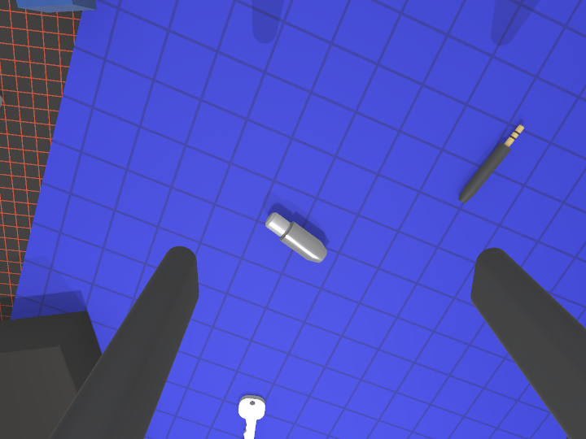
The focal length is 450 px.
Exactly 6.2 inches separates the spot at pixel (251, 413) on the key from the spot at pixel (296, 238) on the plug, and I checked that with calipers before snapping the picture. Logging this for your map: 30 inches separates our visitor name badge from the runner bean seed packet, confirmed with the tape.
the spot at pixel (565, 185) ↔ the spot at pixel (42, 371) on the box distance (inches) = 14.2
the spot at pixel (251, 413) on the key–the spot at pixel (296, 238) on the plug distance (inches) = 6.2
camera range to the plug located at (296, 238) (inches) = 11.4
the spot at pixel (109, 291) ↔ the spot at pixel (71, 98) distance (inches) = 5.3
